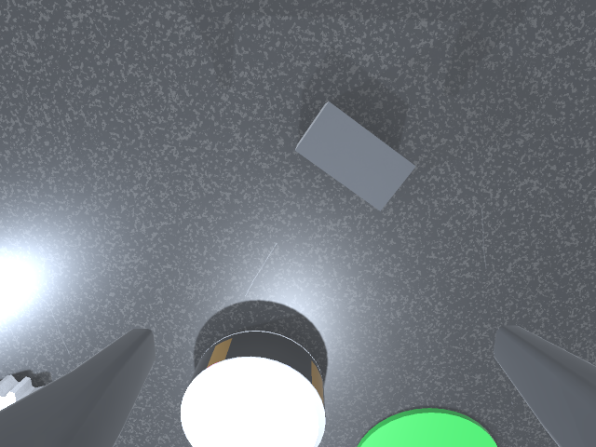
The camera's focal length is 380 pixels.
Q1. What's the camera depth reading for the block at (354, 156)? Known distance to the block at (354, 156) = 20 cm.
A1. 20 cm

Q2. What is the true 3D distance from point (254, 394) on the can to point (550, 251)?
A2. 22.4 cm

